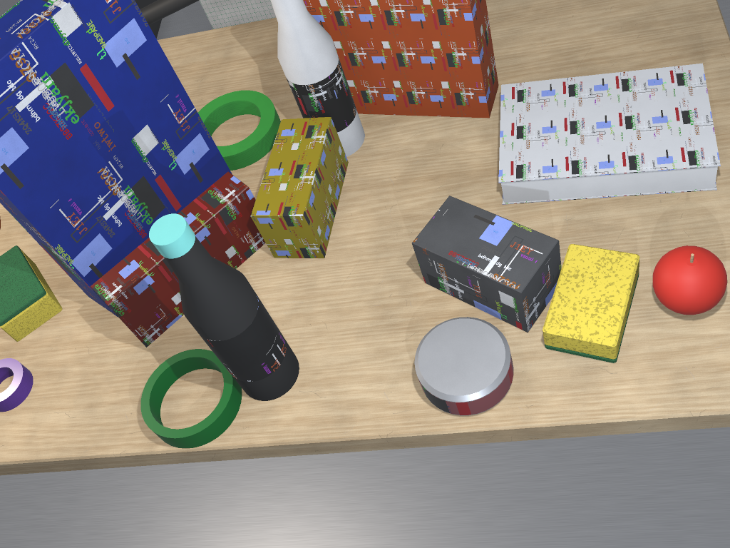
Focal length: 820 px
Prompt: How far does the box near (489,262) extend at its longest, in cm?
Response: About 13.4cm.

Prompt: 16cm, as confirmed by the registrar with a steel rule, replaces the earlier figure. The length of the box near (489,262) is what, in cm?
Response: 16cm.

